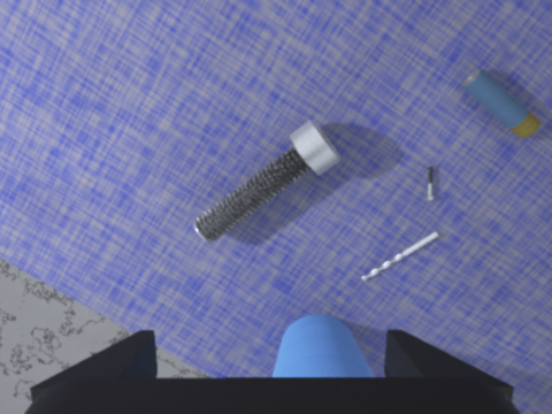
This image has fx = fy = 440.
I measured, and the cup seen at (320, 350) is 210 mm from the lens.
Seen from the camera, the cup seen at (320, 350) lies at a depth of 210 mm.
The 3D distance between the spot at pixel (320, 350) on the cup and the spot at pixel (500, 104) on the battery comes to 141 mm.
